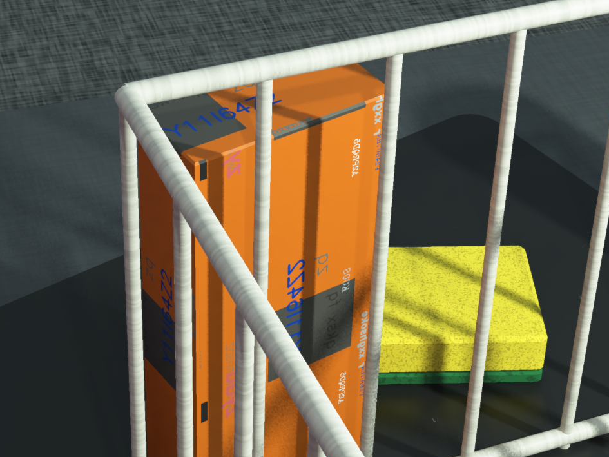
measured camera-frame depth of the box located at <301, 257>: 25.1 inches
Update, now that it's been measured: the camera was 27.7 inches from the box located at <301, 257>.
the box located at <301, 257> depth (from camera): 27.7 inches
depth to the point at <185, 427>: 24.3 inches
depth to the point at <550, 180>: 38.2 inches
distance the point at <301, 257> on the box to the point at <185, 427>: 4.4 inches
